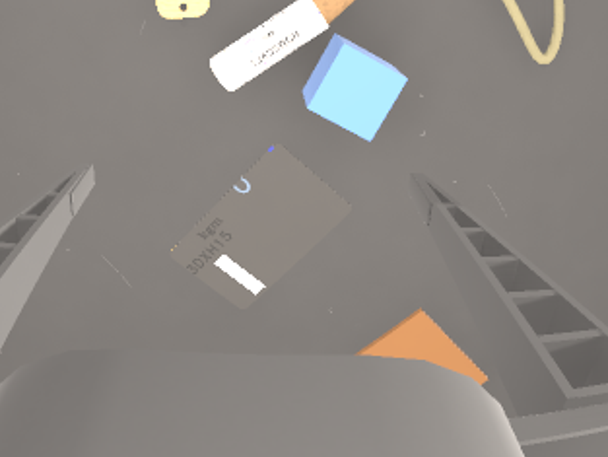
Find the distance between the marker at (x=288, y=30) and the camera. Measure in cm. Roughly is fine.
23
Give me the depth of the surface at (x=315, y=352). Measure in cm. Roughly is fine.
34
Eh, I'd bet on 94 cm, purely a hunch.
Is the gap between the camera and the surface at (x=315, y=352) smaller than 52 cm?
yes
